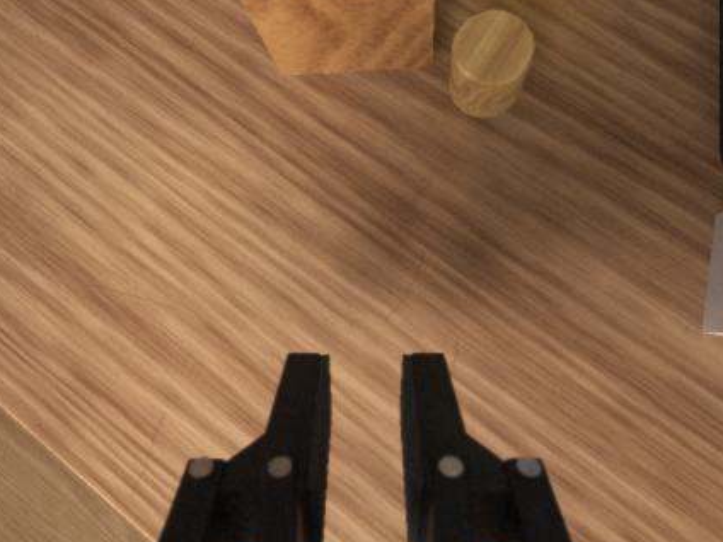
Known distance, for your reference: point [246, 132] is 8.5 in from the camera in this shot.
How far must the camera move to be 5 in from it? 3.5 in
